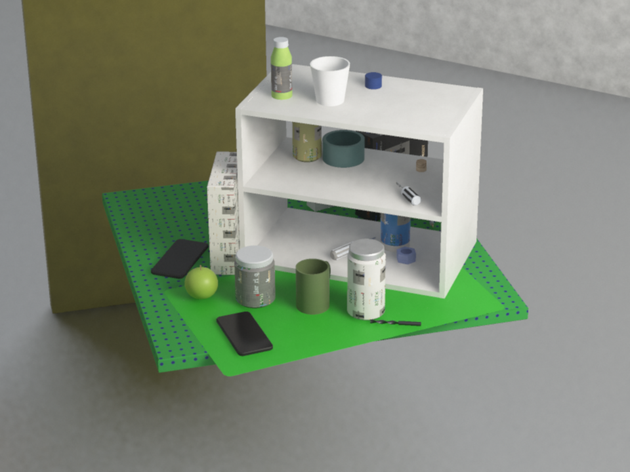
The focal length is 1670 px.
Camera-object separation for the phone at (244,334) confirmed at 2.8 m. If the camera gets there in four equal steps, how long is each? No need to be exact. 0.7 m
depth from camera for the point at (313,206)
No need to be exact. 3.2 m
